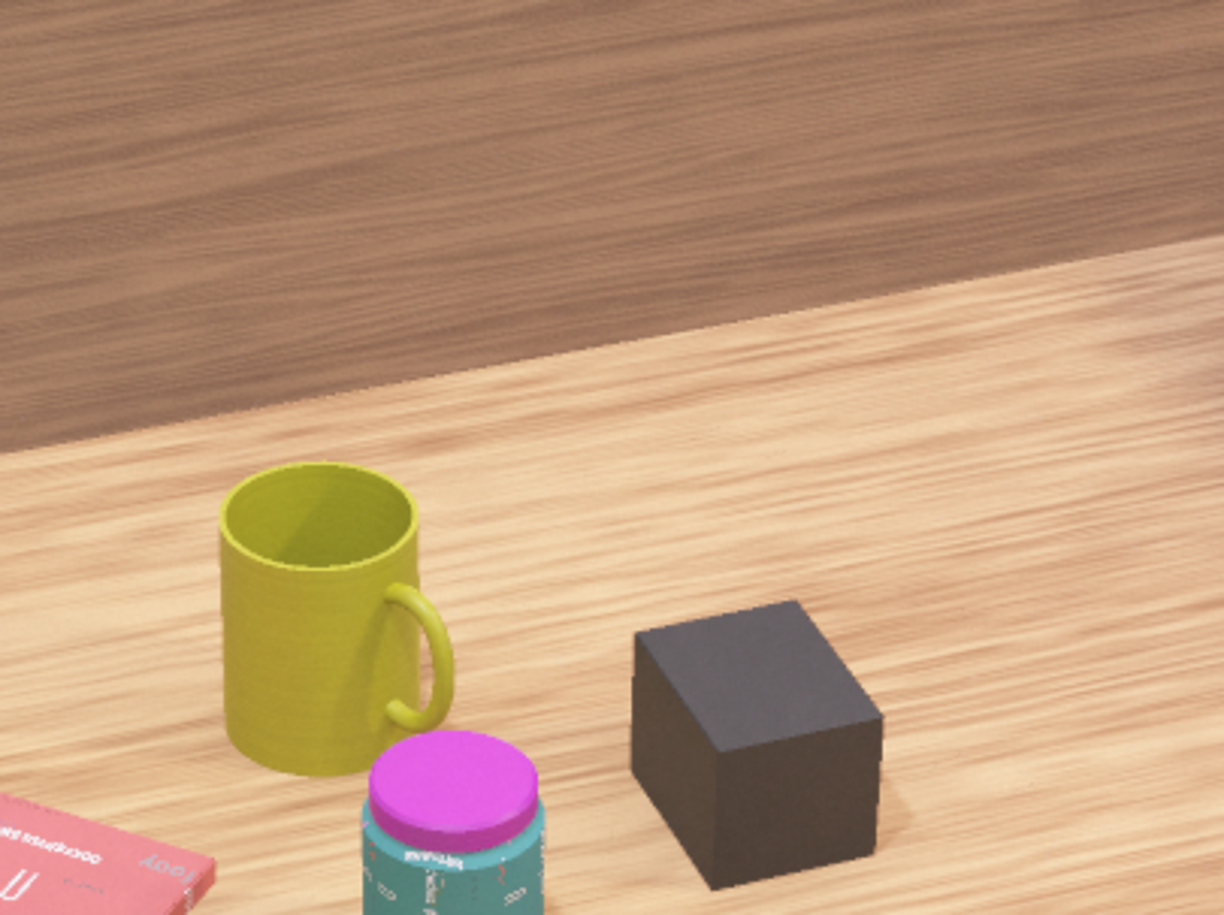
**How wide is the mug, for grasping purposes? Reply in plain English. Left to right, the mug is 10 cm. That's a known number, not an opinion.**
10 cm wide.

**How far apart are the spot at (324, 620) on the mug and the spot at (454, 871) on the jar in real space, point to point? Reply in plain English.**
Straight line: 19 cm.

